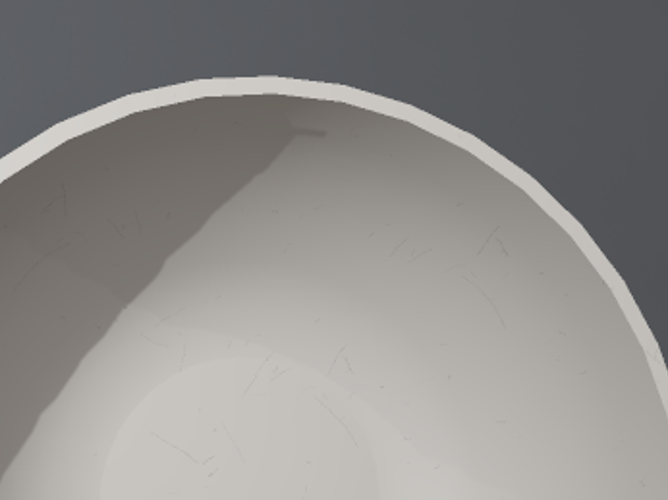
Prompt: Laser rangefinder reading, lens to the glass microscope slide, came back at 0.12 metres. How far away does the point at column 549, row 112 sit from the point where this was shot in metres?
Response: about 0.219 metres

